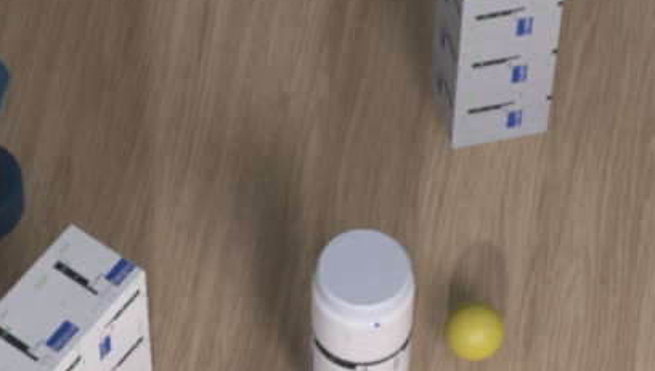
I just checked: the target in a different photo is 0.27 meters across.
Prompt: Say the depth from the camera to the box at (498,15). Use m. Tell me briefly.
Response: Maybe 2.1 meters.

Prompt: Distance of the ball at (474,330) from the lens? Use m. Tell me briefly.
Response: 2.1 meters, roughly.

